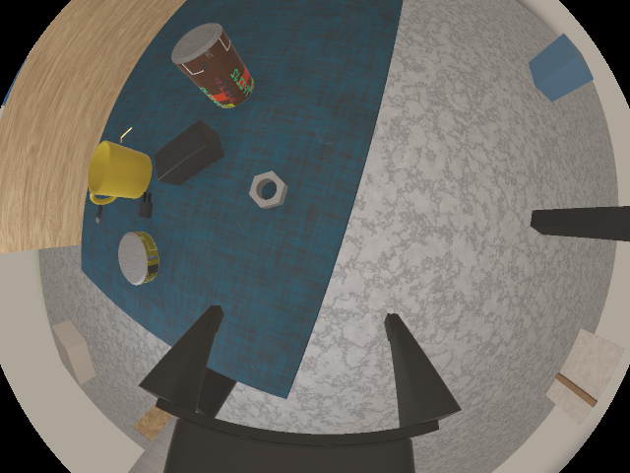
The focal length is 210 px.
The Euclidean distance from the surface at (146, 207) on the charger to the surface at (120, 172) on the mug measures 2.8 in.
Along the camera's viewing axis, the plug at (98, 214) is 10.9 in out.
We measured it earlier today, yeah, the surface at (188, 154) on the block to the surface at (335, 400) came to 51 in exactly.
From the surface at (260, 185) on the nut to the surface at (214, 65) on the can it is 5.8 in.
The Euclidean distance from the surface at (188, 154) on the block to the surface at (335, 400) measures 51 in.
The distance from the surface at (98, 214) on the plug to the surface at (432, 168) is 46.2 in.
